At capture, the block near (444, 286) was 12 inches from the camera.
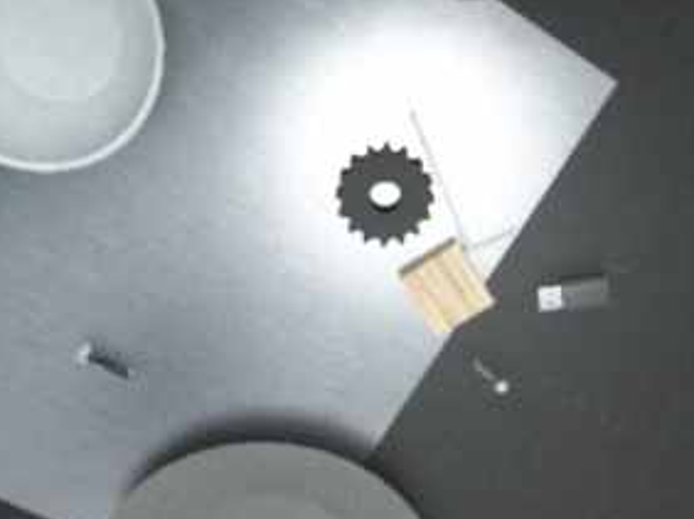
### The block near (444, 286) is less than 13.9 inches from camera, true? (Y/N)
Y.

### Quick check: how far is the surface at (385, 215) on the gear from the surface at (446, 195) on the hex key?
Approximately 1.1 inches.

